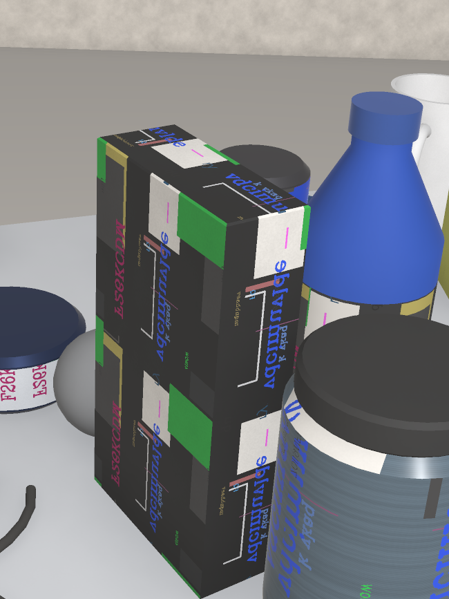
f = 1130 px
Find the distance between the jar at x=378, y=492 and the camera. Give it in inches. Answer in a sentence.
The camera is 15.6 inches from the jar at x=378, y=492.
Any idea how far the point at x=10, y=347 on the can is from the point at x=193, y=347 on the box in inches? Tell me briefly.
7 inches
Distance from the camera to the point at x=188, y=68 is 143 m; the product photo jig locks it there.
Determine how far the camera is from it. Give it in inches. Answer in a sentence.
I think there's been a mix-up: it looks like 143 inches, not 143 m.
